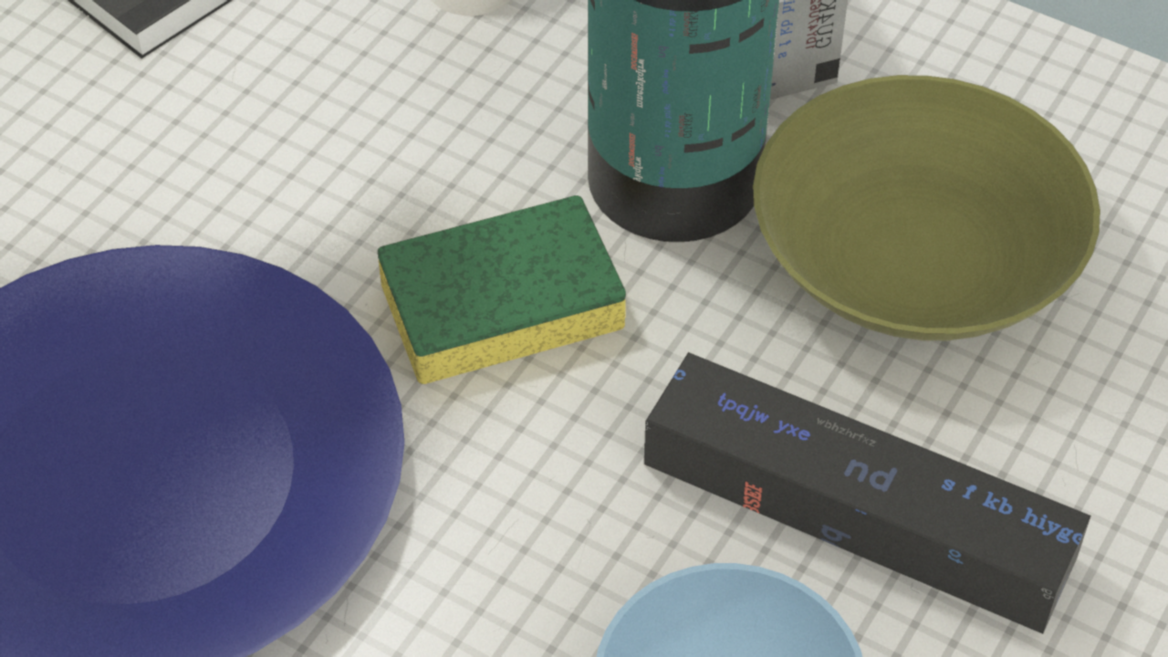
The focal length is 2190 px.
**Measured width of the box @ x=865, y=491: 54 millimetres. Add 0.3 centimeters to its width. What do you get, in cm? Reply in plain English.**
It works out to 5.7 centimeters.

